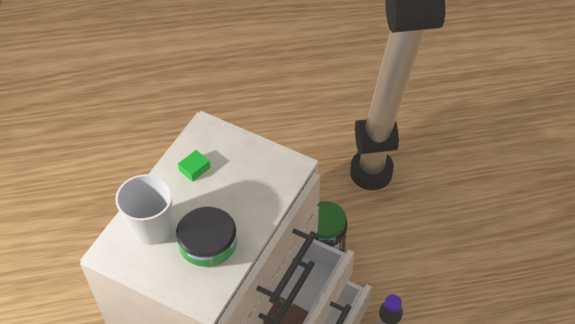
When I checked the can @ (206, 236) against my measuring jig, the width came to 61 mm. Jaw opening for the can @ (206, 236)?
61 mm
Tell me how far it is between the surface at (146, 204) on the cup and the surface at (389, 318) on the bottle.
358 mm
